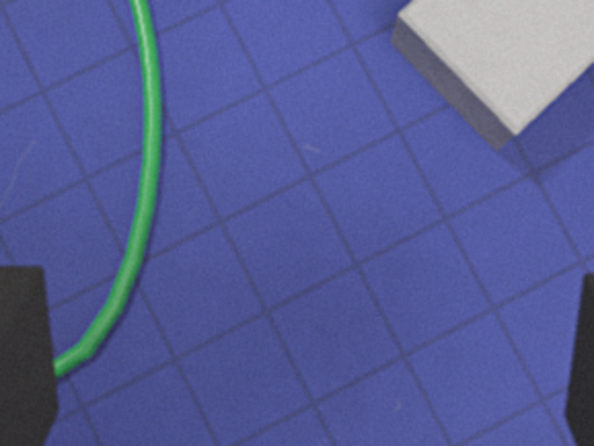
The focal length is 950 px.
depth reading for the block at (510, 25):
200 millimeters
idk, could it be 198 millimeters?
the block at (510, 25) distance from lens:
200 millimeters
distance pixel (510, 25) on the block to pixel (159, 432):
120 millimeters
